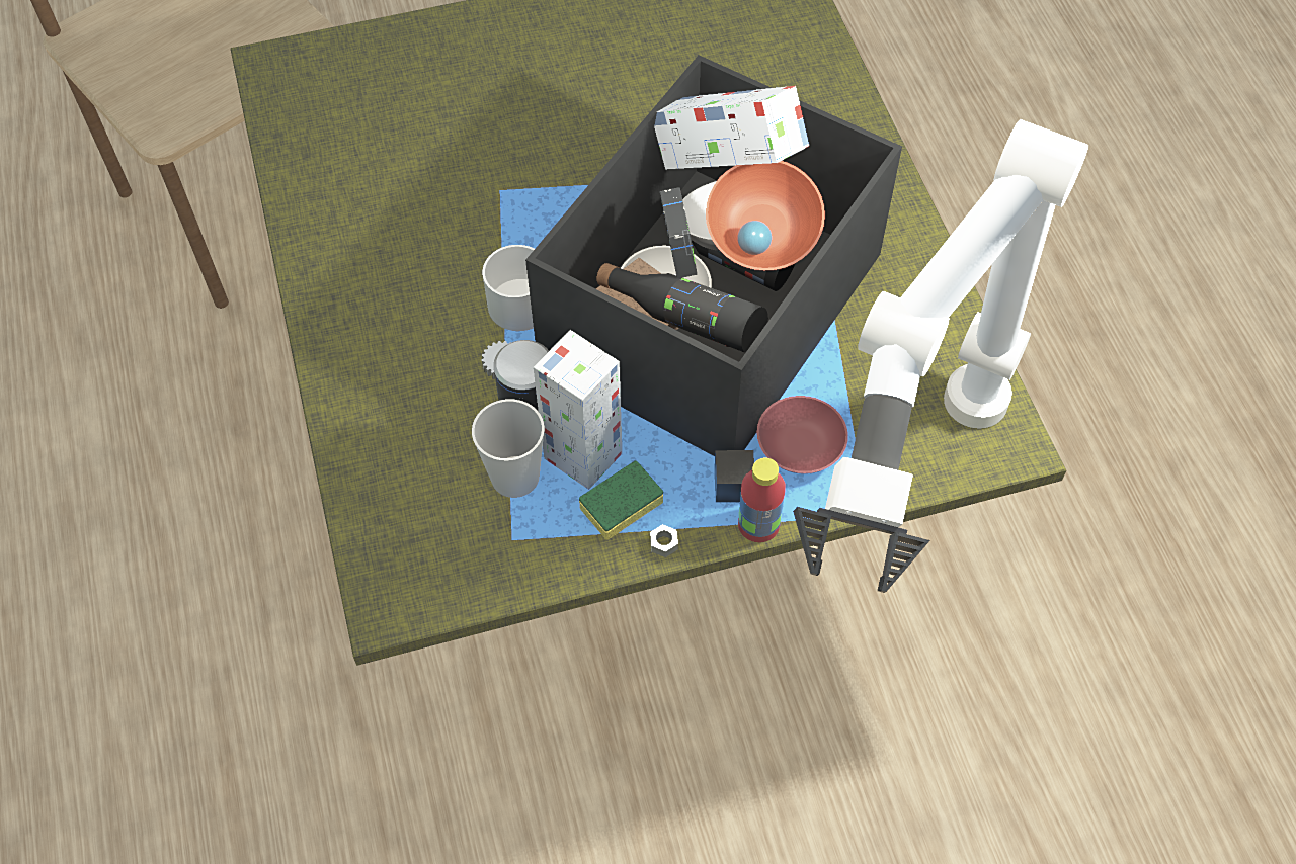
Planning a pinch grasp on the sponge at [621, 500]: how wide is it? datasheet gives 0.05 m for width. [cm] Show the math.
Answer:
True span = 5.0 cm (your figure)
There's nothing to calculate: the width is 5.0 cm.
